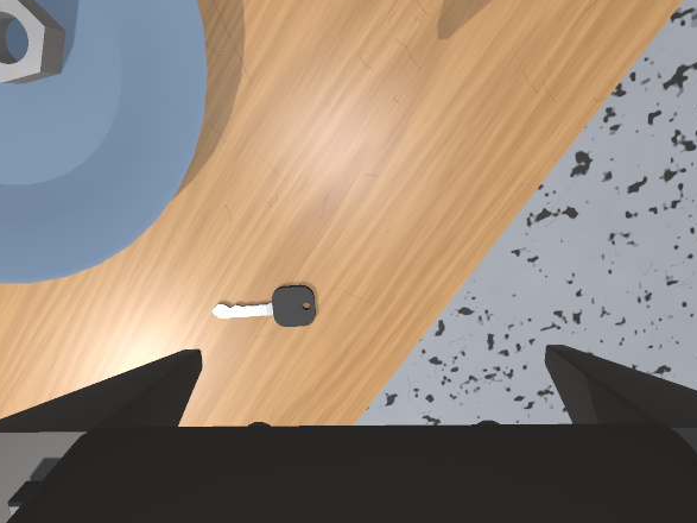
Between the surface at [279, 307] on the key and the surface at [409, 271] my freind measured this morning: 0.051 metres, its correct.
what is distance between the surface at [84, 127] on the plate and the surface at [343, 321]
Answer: 0.115 metres
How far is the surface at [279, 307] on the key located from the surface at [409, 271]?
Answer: 0.051 metres
